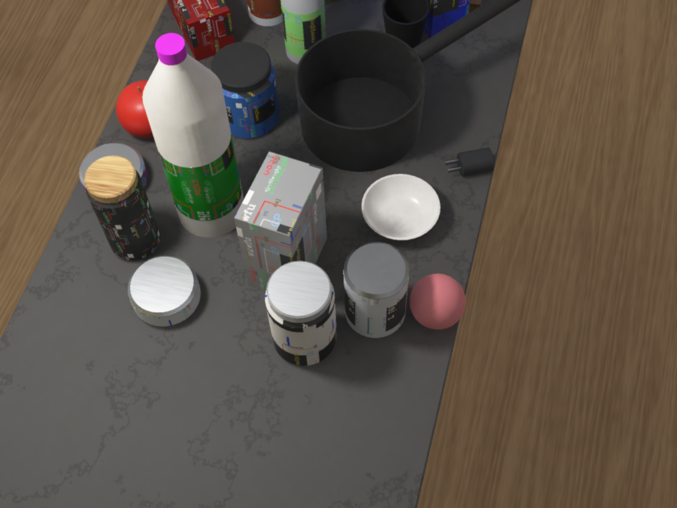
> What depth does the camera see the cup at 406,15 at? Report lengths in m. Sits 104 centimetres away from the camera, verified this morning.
1.04
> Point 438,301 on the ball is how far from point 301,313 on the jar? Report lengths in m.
0.133
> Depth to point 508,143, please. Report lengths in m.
1.851
